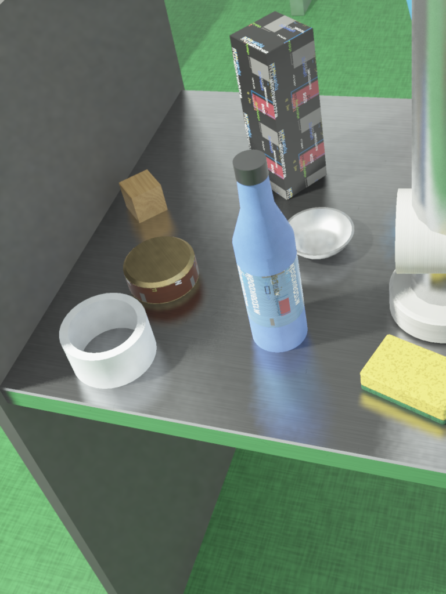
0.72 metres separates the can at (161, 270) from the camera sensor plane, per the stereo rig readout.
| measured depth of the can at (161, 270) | 0.72 metres |
